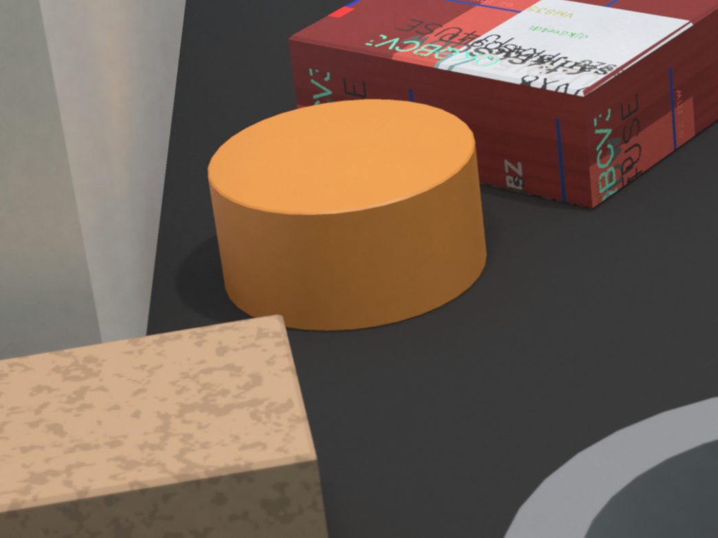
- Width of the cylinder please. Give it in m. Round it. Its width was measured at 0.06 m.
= 0.06
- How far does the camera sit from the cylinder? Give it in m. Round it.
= 0.53
